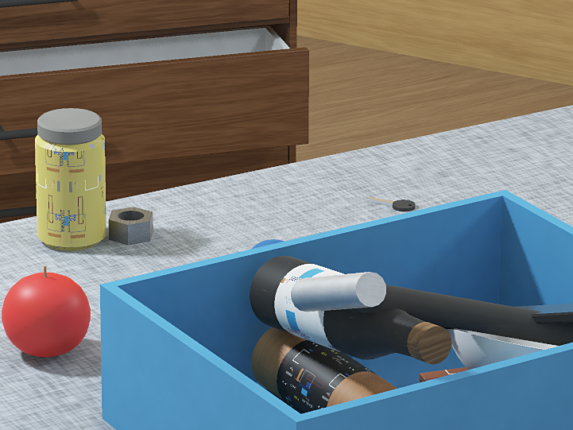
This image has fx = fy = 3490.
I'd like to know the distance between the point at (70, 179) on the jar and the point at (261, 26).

about 1.5 metres

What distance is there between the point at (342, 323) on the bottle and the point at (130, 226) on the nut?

about 0.5 metres

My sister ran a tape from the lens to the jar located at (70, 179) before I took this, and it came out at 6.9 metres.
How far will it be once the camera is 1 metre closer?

5.9 metres

